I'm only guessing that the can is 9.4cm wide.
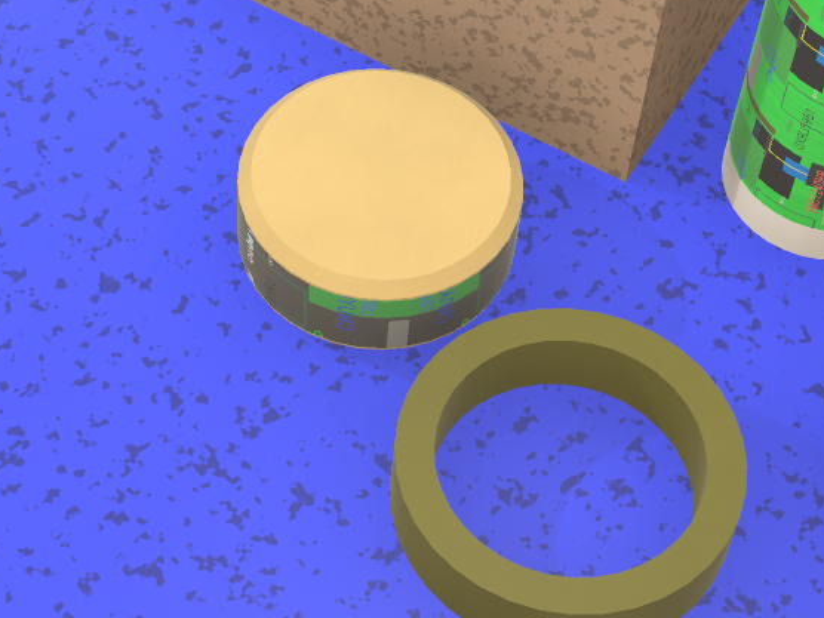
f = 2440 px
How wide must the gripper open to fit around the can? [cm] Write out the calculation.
Depth ≈ 71.7 cm
Edge pixels: (237, 208), (520, 208)
Size in the image = 520 - 237 = 283 px
Actual size = depth * size in the image / focal length = 71.7 * 283 / 2440 = 8.3 cm
